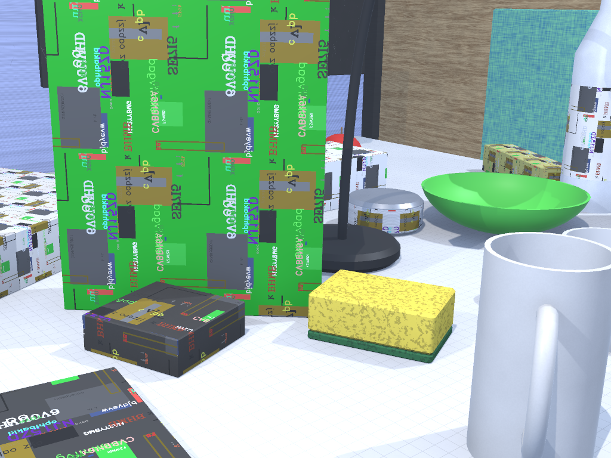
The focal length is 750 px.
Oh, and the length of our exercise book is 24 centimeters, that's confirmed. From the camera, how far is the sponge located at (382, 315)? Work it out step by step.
Actual size ~ 10.6 cm
Opposite edges: (308, 303), (452, 327)
Size in the image = sqrt((452 - 308)**2 + (327 - 303)**2) = 146 px
Distance = focal length * actual size / size in the image = 750 * 10.6 / 146 = 54.5 cm
